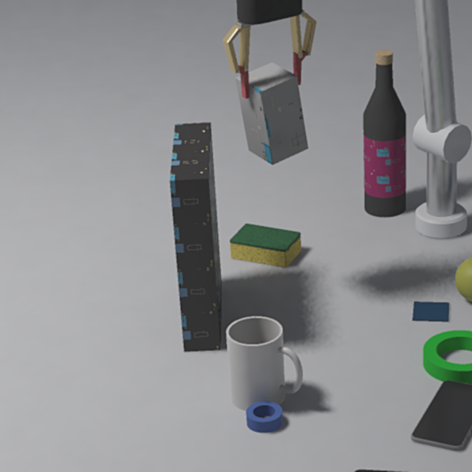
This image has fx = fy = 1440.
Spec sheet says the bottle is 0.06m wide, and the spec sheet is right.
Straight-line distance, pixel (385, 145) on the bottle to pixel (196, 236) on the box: 0.44m.
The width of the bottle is 0.06m.
